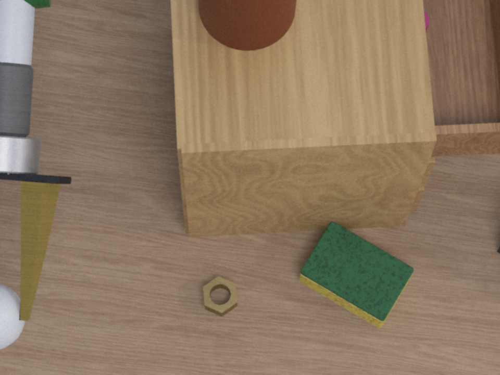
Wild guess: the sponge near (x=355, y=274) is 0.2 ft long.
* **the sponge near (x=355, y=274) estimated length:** 0.3 ft
